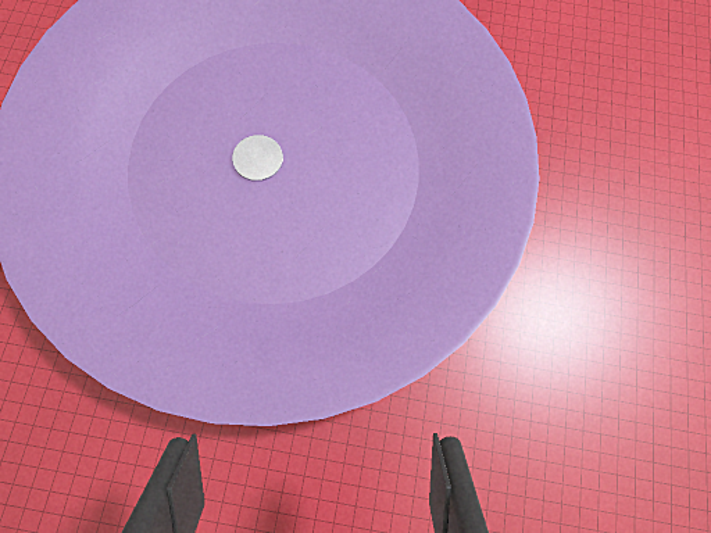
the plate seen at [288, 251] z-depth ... 24.5 cm
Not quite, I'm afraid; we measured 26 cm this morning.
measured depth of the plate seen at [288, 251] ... 26 cm
